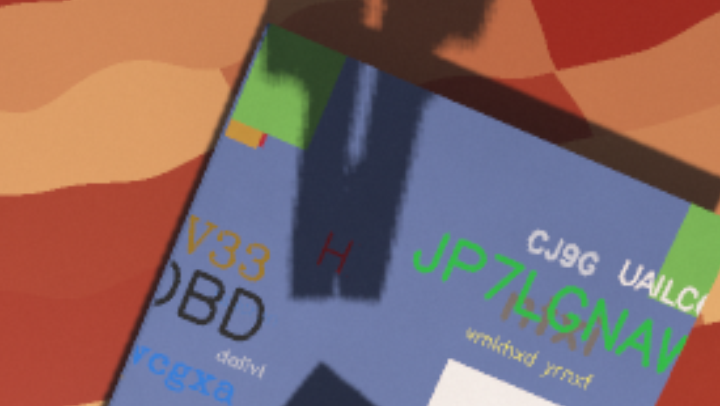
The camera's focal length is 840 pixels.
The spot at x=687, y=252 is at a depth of 23.5 centimetres.
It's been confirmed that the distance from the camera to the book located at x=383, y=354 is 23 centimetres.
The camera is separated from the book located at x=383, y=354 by 23 centimetres.
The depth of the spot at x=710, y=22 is 25.6 centimetres.
